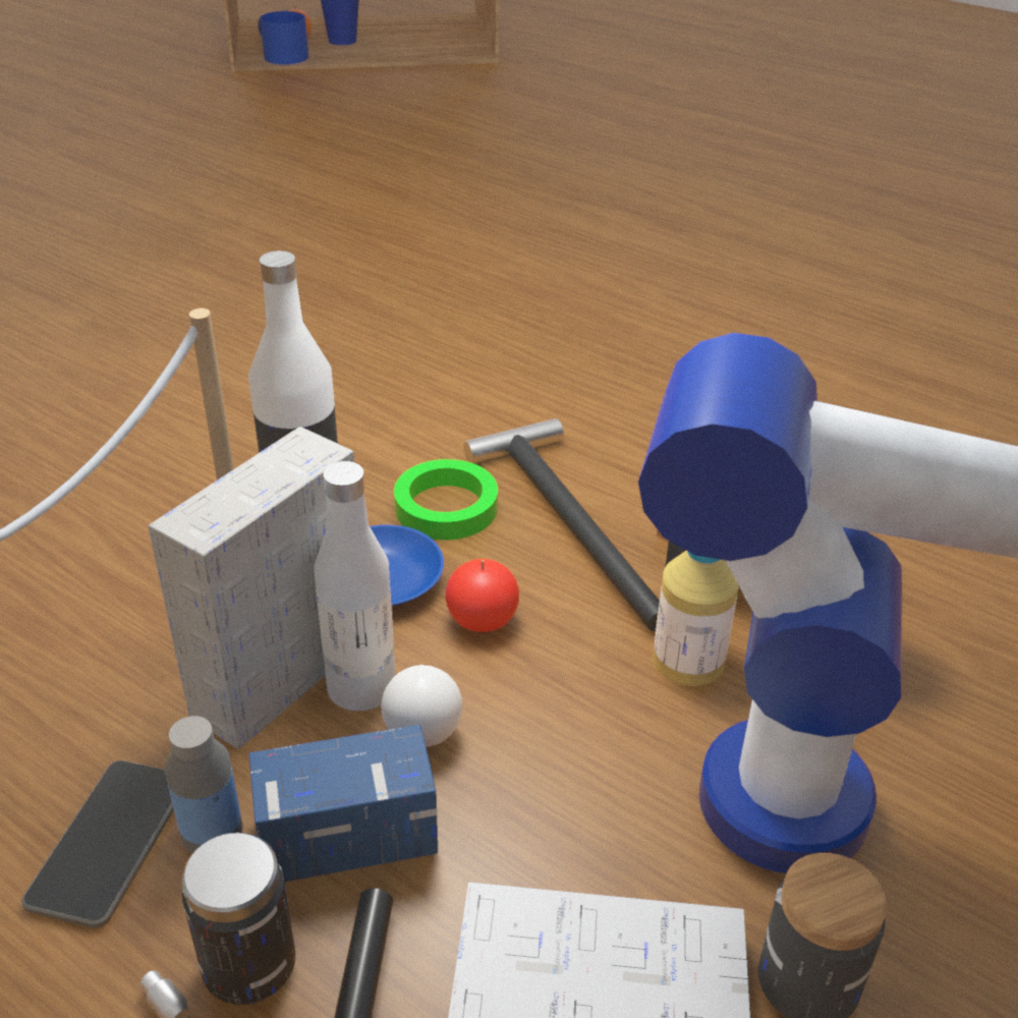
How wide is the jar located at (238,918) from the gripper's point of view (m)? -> 0.062 m
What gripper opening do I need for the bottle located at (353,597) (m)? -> 0.057 m
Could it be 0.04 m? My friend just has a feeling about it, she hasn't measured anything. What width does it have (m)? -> 0.057 m
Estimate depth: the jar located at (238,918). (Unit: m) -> 0.761 m
